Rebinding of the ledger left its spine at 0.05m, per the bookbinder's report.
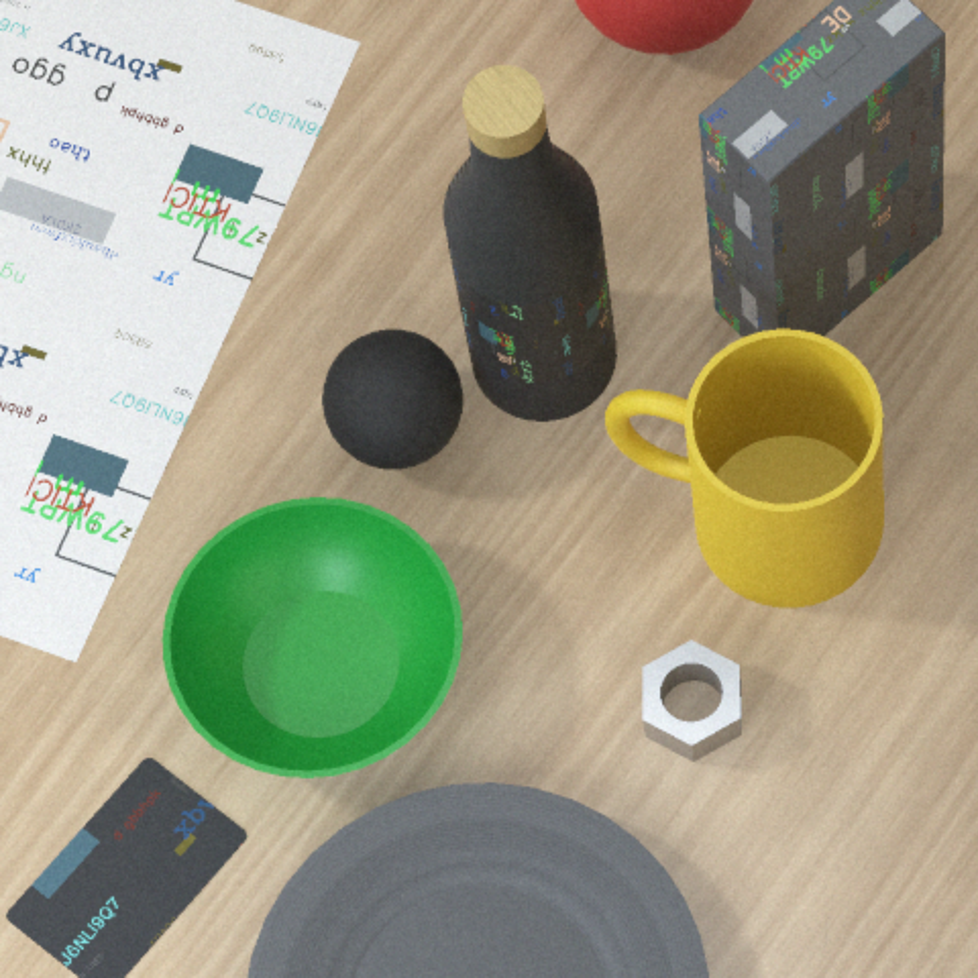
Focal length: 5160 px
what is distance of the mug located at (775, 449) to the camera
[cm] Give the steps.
Actual size: about 9.1 cm
Opposite edges: (694, 521), (874, 383)
Size in pixels = sqrt((874 - 694)^2 + (521 - 383)^2) = 227 px
Depth = focal length * actual size / size in pixels = 5160 * 9.1 / 227 = 206.9 cm
